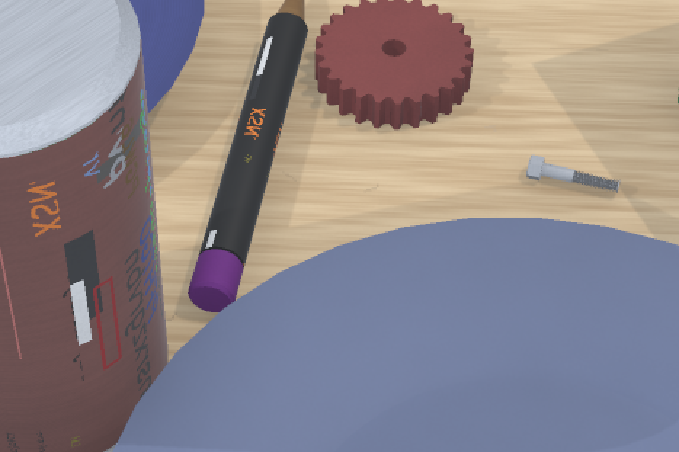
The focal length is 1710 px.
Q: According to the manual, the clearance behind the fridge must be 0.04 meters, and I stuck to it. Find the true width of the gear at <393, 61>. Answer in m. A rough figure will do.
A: Looks like 0.05 meters.
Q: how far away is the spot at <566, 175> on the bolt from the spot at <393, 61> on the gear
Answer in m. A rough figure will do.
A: Straight line: 0.06 meters.
